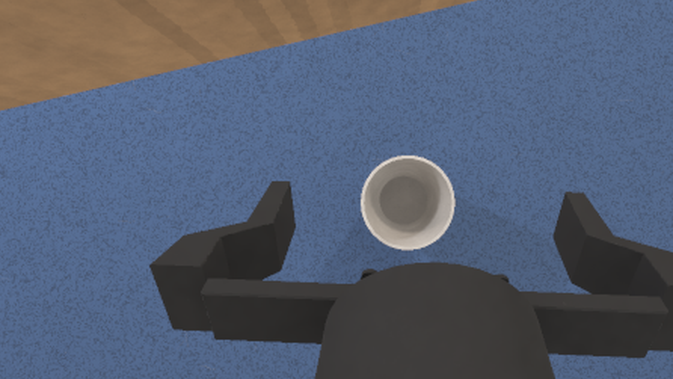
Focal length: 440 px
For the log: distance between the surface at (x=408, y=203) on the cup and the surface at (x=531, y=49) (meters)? about 0.243 meters
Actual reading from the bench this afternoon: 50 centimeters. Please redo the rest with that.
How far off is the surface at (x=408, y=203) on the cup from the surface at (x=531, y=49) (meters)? 0.5 meters
